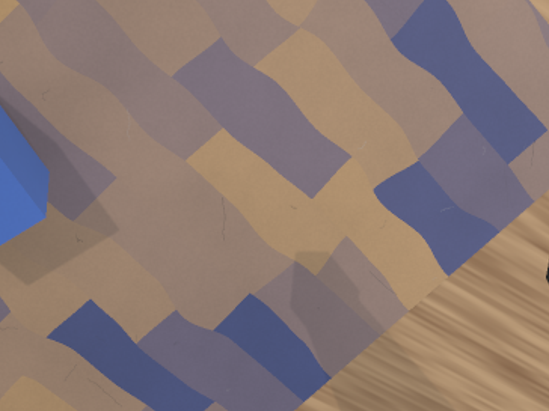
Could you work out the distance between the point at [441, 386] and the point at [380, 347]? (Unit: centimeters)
2.6 cm.
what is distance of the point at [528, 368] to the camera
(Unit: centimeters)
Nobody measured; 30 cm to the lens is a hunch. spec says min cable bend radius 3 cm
30.4 cm.
